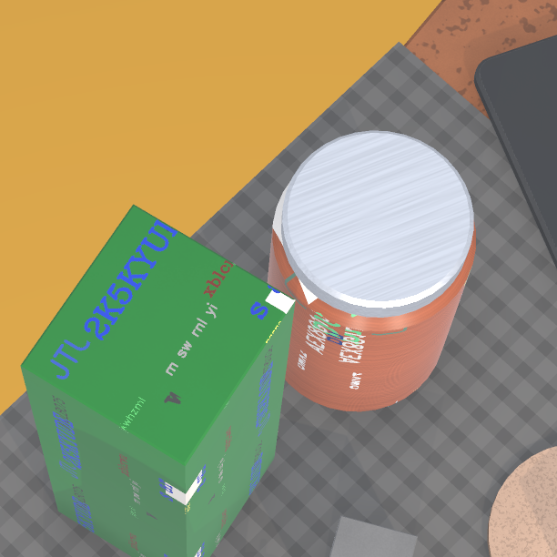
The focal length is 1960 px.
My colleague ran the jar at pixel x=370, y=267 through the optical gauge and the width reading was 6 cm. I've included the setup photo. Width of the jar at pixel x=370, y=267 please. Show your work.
Real span ≈ 6.0 cm (your figure)
Answer: 6.0 cm
